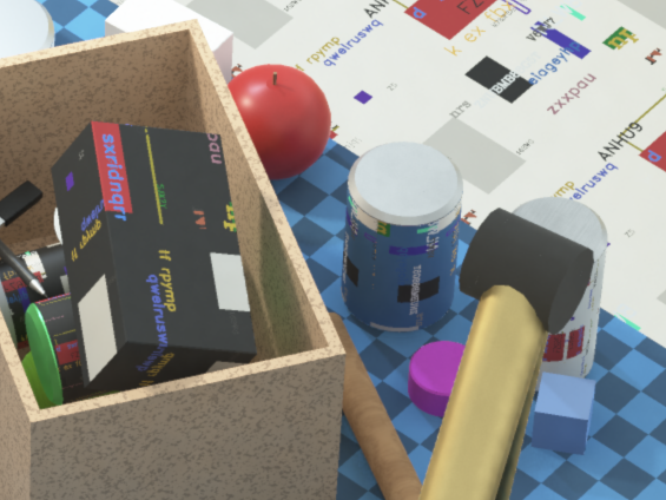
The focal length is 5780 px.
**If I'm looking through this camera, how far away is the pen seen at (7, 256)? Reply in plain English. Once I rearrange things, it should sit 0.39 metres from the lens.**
It's about 3.67 metres away.

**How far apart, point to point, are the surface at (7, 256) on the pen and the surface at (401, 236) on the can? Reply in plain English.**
That's roughly 0.25 metres.

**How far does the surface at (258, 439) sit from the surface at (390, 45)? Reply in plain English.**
~1.63 metres

